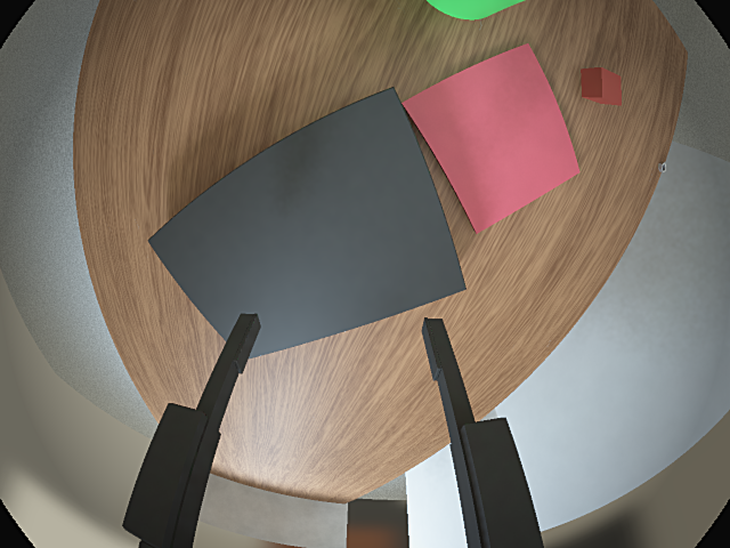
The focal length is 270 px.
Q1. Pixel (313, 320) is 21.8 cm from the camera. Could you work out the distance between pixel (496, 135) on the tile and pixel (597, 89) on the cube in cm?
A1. 10.8 cm

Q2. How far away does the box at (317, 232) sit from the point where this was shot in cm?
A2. 17.7 cm

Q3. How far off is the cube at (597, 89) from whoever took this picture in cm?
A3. 11.7 cm

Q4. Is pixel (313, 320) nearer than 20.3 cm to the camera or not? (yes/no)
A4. no

